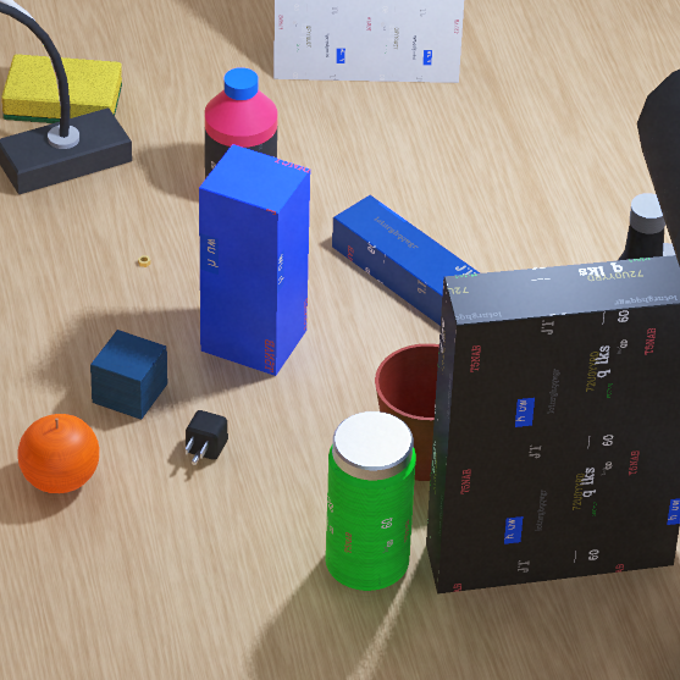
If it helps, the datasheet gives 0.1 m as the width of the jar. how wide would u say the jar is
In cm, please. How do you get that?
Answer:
Physical size = 10.0 cm (your figure)
So the width is 10.0 cm.
